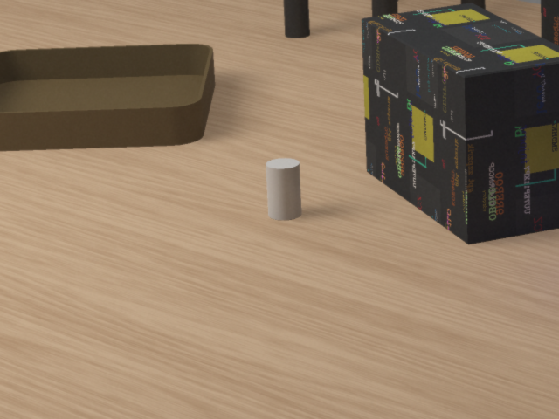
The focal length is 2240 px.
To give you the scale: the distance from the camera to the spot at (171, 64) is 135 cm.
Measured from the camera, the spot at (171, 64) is 135 cm away.
